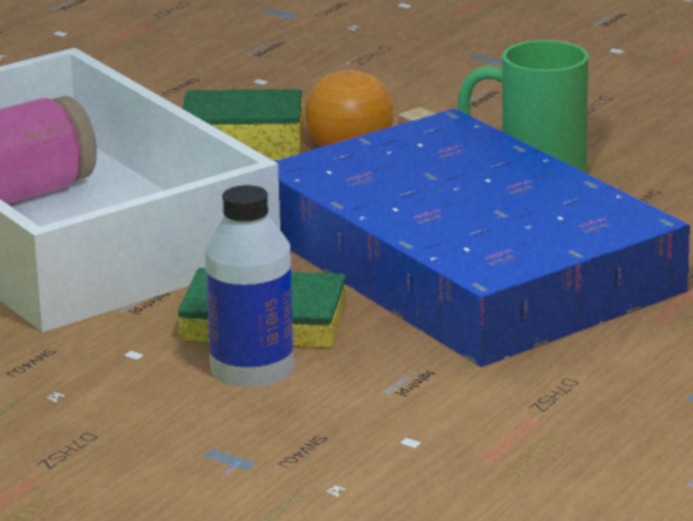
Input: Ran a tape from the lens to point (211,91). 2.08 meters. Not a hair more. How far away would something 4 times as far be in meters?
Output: 8.32 meters.
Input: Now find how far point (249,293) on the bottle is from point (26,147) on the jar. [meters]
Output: Roughly 0.34 meters.
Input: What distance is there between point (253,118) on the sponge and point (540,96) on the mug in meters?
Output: Roughly 0.24 meters.
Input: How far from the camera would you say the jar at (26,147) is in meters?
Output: Roughly 1.94 meters.
